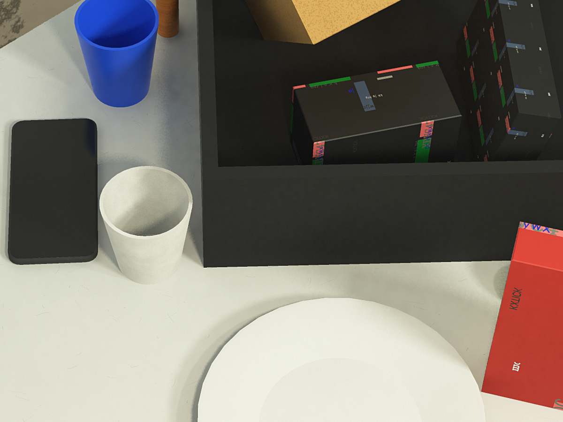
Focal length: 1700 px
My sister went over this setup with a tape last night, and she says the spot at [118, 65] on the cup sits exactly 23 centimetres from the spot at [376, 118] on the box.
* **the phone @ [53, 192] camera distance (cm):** 145
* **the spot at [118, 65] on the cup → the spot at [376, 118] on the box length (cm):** 23
